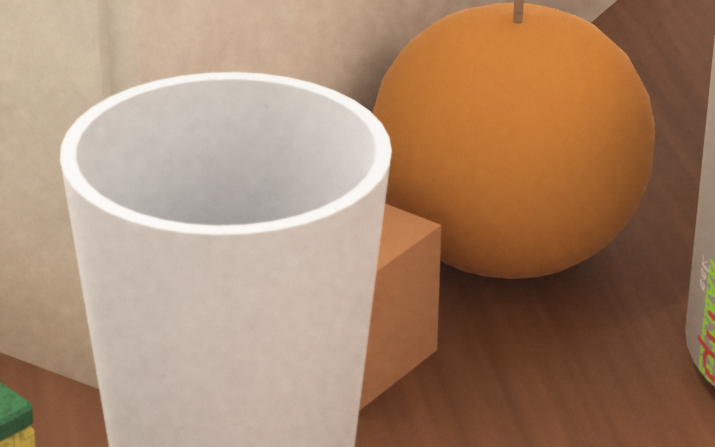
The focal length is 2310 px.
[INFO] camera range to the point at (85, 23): 53 centimetres
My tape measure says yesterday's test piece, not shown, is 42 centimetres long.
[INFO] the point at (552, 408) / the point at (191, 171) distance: 13 centimetres
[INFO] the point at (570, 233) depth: 60 centimetres
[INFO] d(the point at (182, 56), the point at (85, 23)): 3 centimetres
